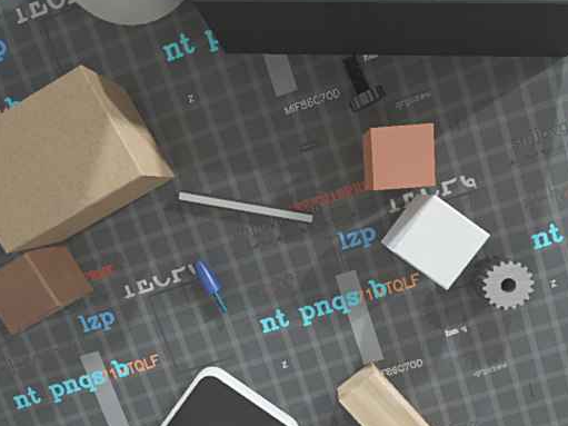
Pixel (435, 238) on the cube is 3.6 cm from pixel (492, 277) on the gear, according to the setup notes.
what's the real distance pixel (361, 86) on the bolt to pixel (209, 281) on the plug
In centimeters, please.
10.5
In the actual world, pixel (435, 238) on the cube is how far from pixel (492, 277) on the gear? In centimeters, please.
3.6
